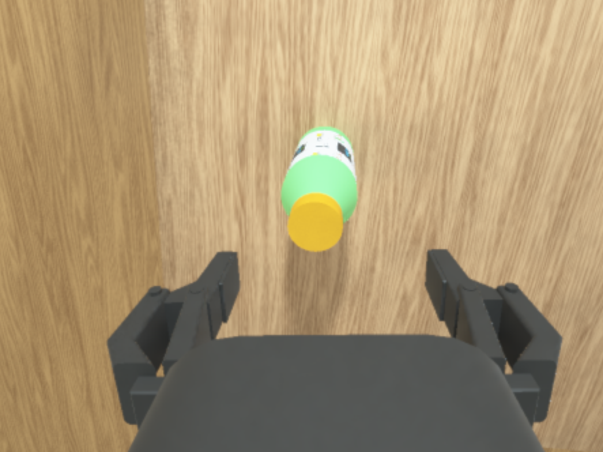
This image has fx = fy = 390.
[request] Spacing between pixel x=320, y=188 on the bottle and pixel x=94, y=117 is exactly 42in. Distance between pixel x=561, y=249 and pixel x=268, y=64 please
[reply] Approximately 12.6in
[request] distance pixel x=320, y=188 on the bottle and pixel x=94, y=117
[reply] 42in
